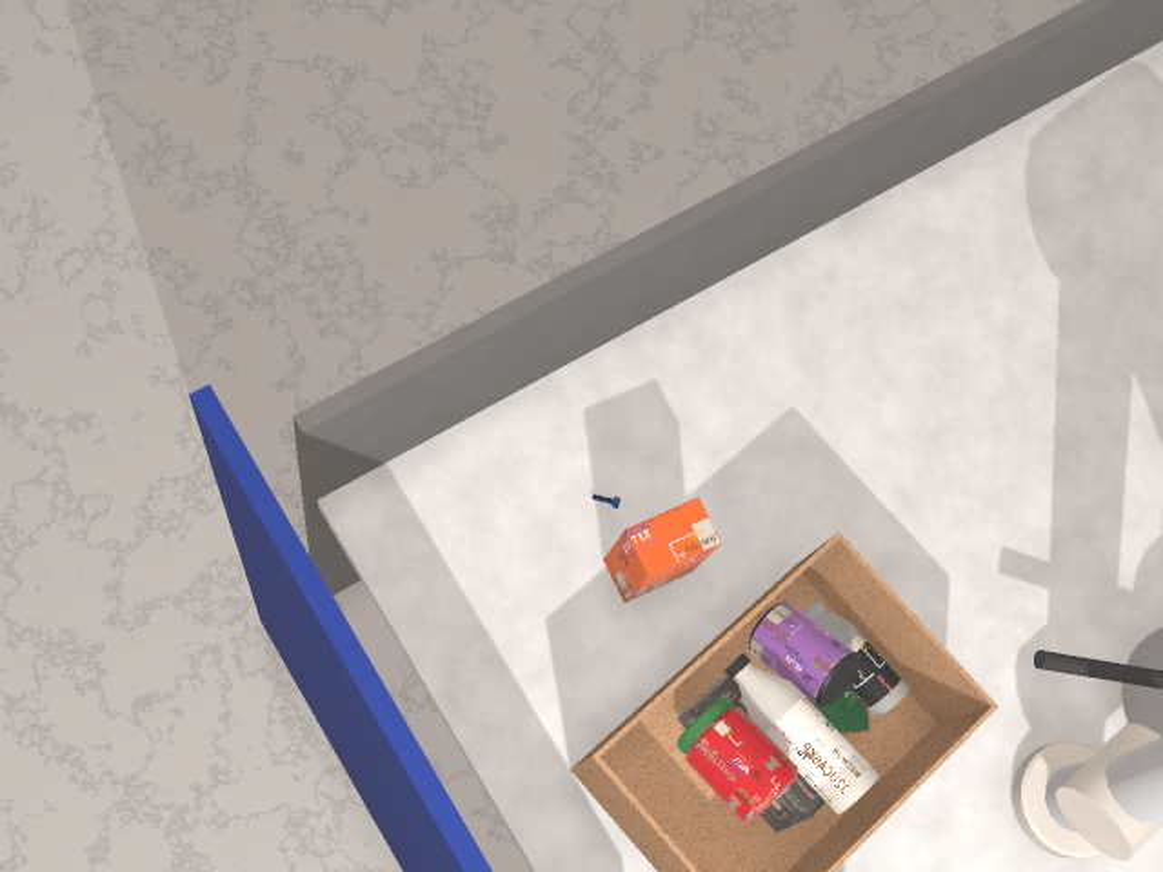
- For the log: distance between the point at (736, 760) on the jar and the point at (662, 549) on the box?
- 0.25 m
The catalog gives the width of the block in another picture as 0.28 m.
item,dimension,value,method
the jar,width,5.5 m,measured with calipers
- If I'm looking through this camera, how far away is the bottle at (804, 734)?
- 1.66 m
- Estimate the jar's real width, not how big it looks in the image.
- About 0.08 m, going by the photo. Is 5.5 m a typo?
